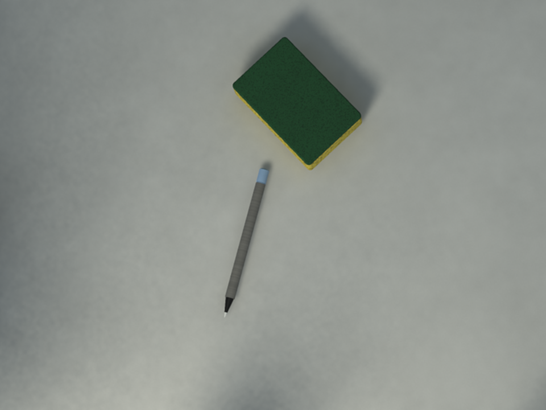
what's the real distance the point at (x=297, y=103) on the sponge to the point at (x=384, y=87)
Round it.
8 cm
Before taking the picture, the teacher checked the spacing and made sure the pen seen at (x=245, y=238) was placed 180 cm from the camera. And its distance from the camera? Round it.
180 cm
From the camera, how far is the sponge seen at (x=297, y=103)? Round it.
180 cm
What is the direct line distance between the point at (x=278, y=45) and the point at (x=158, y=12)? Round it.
12 cm
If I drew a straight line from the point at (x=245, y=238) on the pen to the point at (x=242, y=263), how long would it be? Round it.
2 cm
